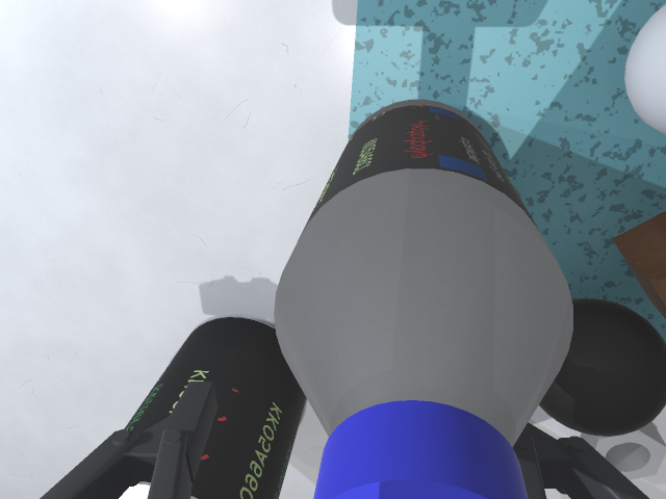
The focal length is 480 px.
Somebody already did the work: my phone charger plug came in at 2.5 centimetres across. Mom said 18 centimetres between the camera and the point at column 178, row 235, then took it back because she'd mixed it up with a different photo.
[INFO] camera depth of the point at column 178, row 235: 24.2 centimetres
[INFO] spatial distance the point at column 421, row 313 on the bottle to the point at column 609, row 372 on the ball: 13.7 centimetres
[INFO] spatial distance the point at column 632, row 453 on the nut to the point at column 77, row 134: 32 centimetres
